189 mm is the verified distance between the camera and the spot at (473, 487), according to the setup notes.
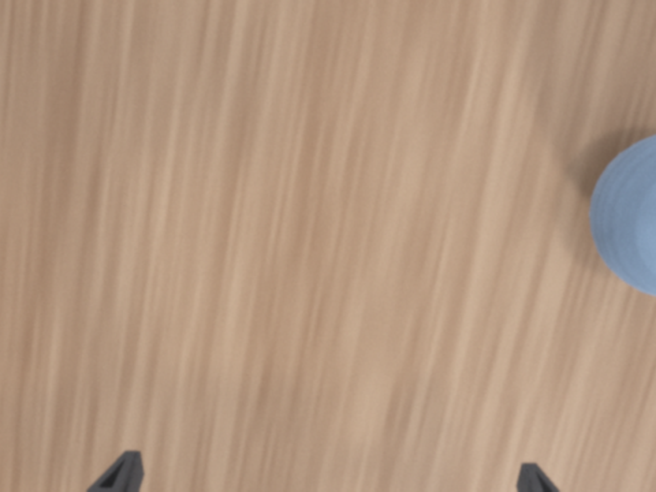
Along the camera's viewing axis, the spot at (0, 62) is 172 mm out.
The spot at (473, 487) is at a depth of 189 mm.
